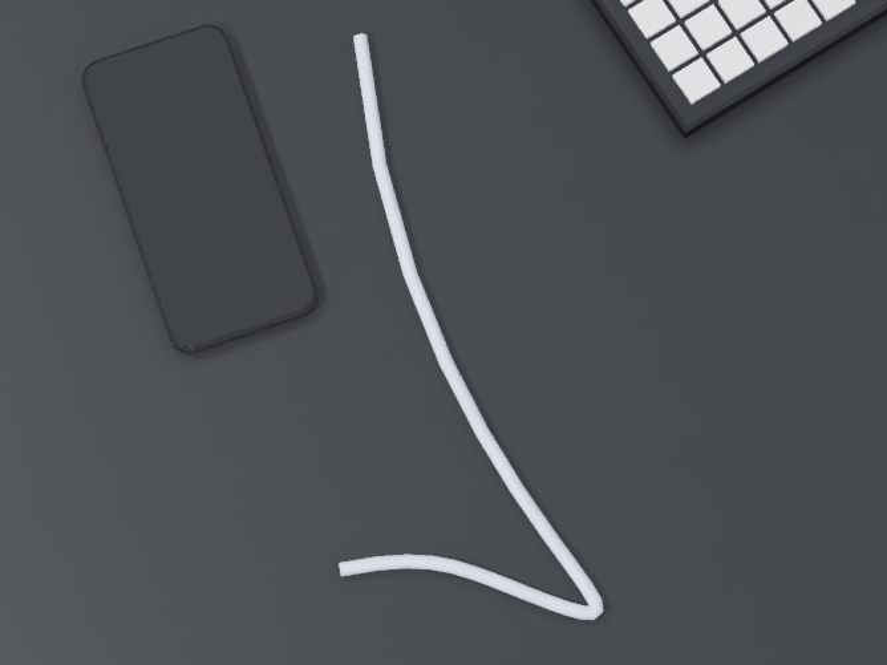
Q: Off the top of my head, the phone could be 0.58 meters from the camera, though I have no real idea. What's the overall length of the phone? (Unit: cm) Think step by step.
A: Depth ≈ 195.7 cm
Opposite edges: (149, 42), (249, 333)
Size in pixels = √((249 - 149)² + (333 - 42)²) = 308 px
Focal length ≈ 4210 px
Physical size = depth × size in pixels / focal length = 195.7 × 308 / 4210 = 14.3 cm
